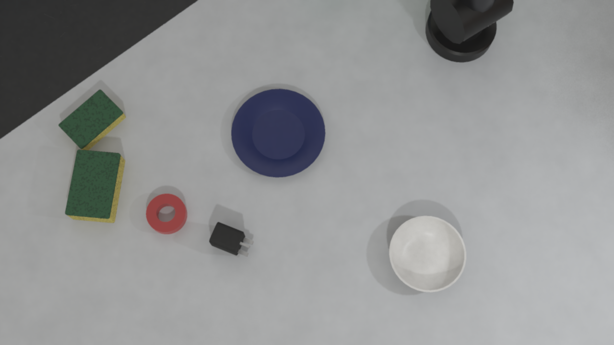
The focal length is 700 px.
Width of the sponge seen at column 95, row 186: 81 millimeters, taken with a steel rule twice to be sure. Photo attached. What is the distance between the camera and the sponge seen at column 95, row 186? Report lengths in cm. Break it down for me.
Physical span ≈ 8.1 cm, as given
Edge pixels: (71, 182), (120, 190)
Span in pixels = √((120 − 71)² + (190 − 182)²) = 50 px
Depth = focal length × physical span ÷ span in pixels = 700 × 8.1 ÷ 50 = 113.4 cm
